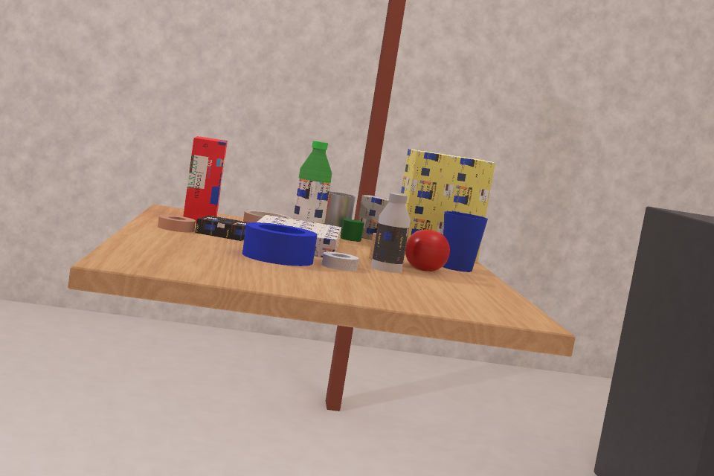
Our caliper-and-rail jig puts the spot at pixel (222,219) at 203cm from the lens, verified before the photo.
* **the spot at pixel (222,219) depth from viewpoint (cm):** 203
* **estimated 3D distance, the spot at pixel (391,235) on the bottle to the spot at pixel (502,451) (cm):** 235
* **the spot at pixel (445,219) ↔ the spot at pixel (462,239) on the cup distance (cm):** 6
